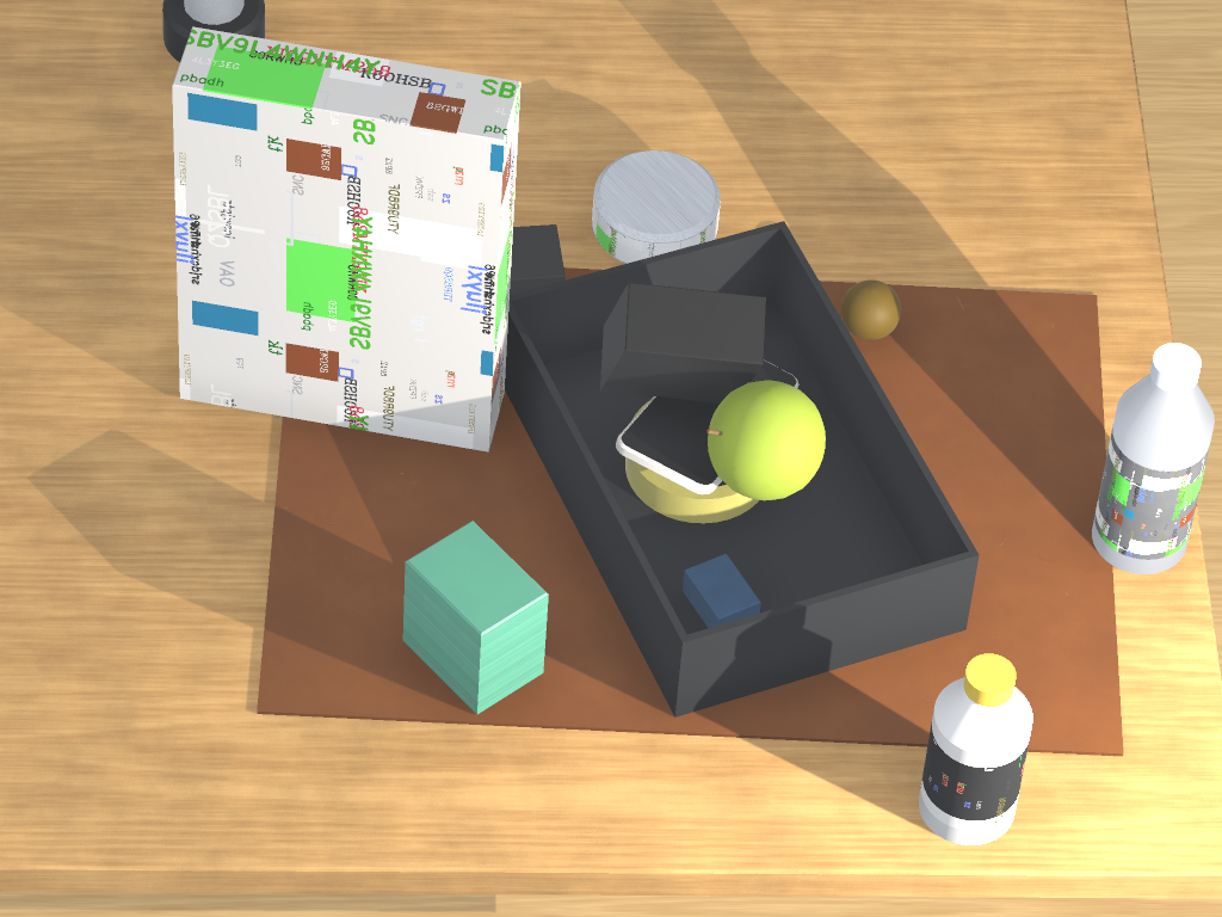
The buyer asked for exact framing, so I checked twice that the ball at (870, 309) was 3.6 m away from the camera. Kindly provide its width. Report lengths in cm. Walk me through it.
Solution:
Distance from the camera = 360.0 cm (given)
Edge pixels: (841, 309), (900, 309)
Size in the image = 900 − 841 = 59 px
Focal length ≈ 4820 px
Actual size = distance from the camera × size in the image / focal length = 360.0 × 59 / 4820 = 4.4 cm
